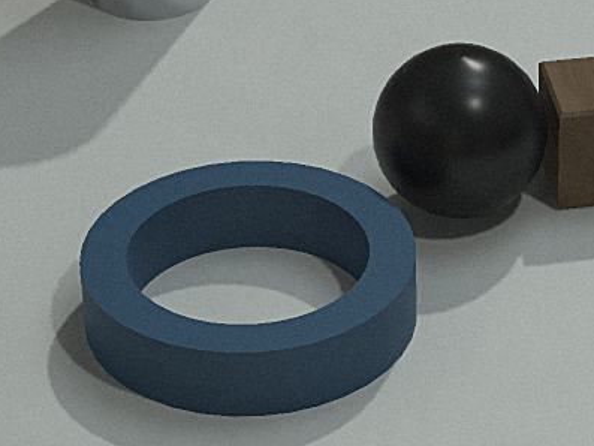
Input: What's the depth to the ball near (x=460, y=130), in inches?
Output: 41.9
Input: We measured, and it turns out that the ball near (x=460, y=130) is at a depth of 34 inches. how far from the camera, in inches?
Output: 34
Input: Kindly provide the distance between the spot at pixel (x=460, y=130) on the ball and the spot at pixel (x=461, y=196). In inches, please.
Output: 0.7
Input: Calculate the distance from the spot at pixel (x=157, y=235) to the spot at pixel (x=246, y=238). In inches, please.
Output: 1.1
